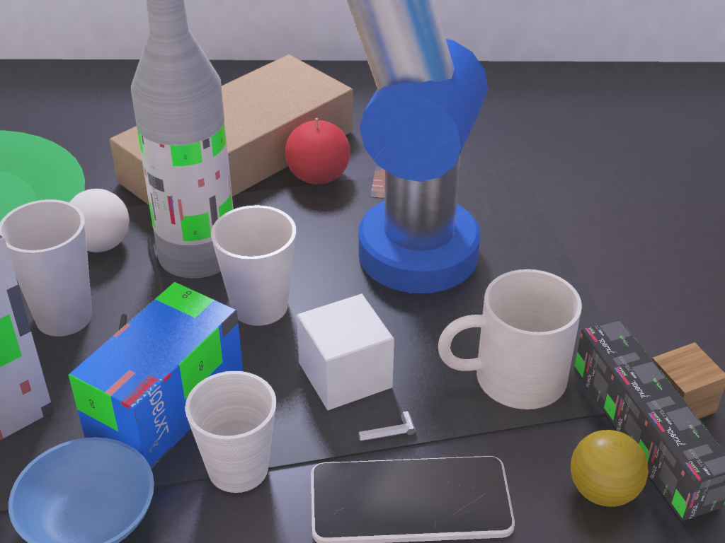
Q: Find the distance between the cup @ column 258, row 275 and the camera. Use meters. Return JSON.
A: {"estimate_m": 0.901}
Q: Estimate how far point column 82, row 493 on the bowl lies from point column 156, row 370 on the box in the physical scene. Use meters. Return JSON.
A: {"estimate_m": 0.109}
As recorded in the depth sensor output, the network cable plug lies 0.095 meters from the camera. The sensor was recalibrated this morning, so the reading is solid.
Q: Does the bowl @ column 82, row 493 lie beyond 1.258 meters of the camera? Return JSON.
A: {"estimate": false}
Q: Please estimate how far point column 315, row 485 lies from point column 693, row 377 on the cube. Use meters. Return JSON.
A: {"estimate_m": 0.311}
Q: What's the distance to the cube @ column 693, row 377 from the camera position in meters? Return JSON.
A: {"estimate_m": 0.847}
